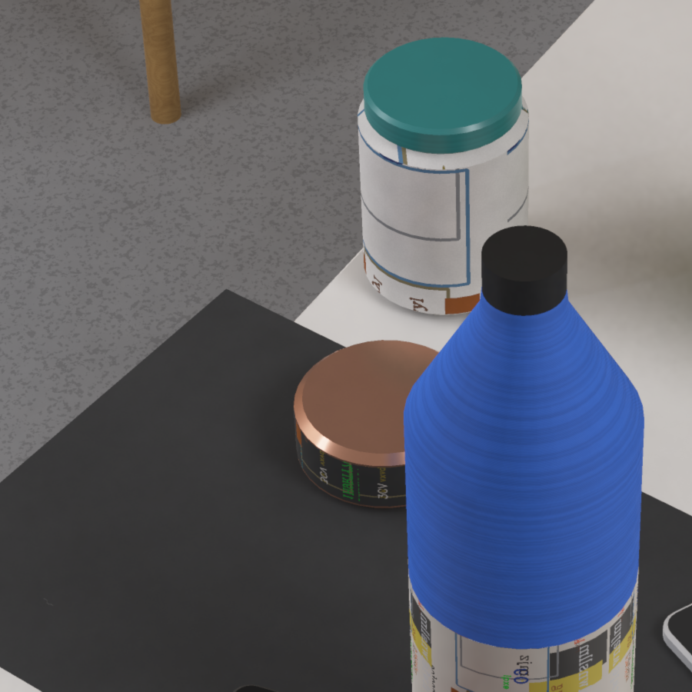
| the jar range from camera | 1.432 metres |
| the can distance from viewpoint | 1.397 metres |
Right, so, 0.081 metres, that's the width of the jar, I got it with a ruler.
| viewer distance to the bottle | 1.079 metres |
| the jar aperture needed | 0.081 metres |
